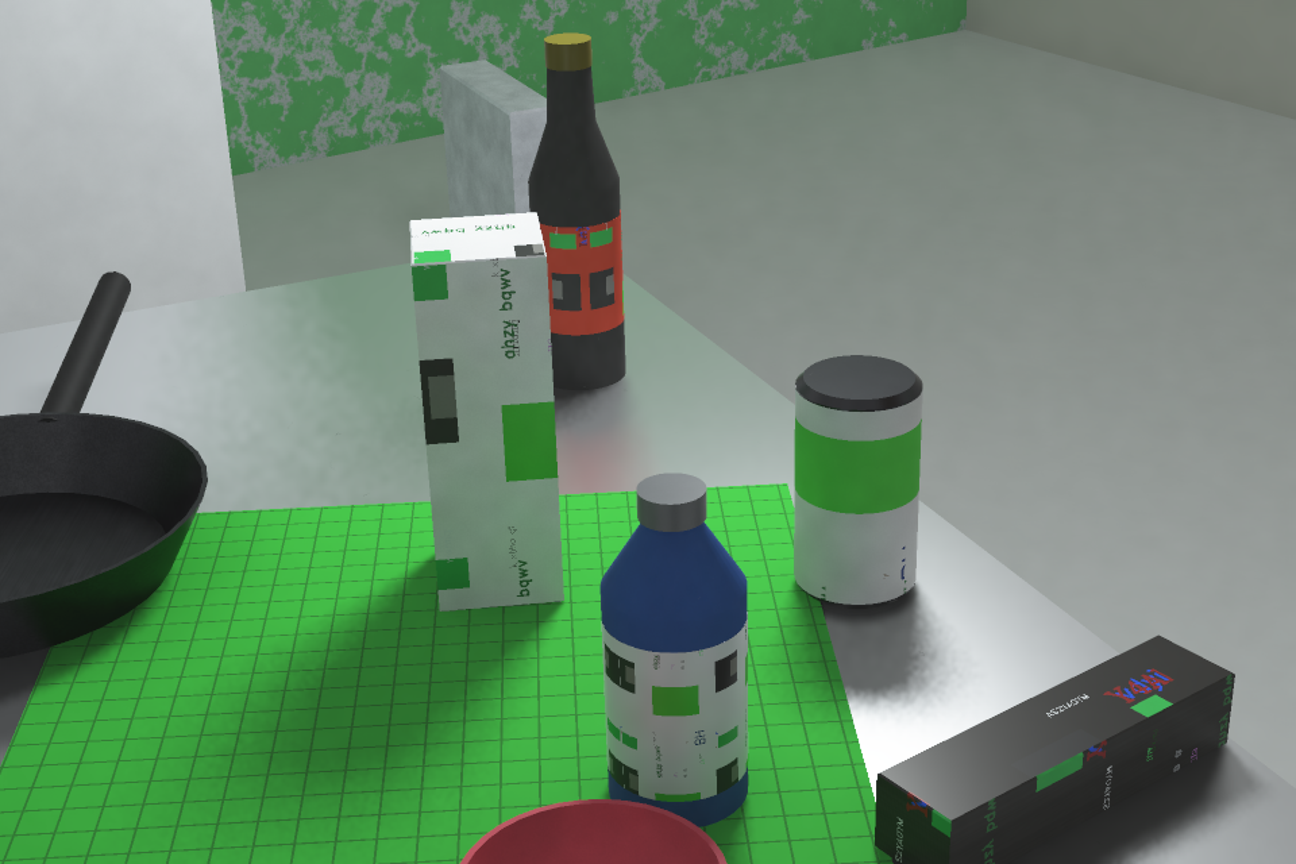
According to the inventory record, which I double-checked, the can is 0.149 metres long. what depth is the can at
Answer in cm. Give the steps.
Real size: about 14.9 cm (as stated)
Edges: (856, 608), (859, 355)
Apparent size = sqrt((859 - 856)^2 + (608 - 355)^2) = 253 px
Focal length: about 1940 px
Distance = focal length * real size / apparent size = 1940 * 14.9 / 253 = 114.3 cm
